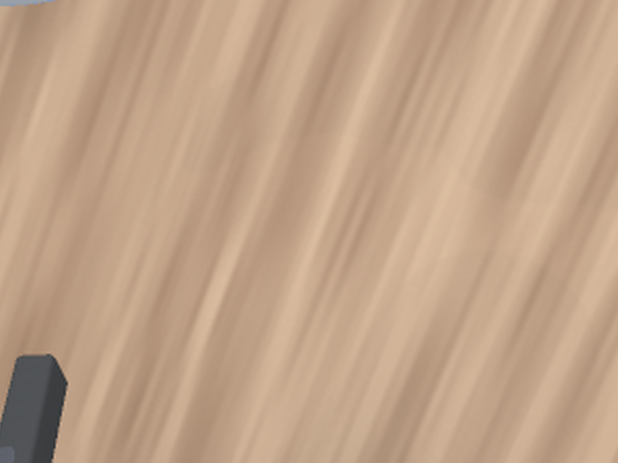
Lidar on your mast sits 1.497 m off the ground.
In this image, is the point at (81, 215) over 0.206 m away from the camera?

no

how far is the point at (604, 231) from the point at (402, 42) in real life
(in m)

approx. 0.046 m

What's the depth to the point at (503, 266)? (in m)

approx. 0.133 m

